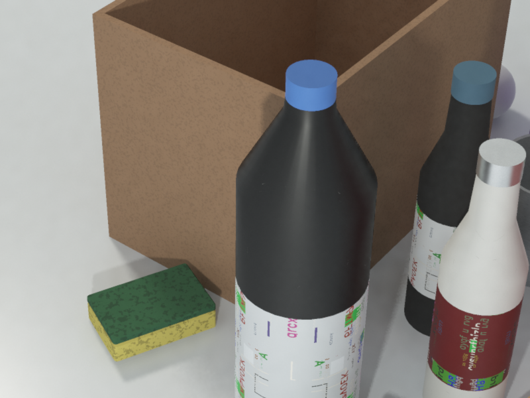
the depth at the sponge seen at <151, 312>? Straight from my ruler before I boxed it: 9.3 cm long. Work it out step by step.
True size = 9.3 cm, as given
Opposite edges: (96, 330), (206, 291)
Size in pixels = √((206 − 96)² + (330 − 291)²) = 117 px
Focal length ≈ 1310 px
Depth = focal length × true size ÷ size in pixels = 1310 × 9.3 ÷ 117 = 104.1 cm
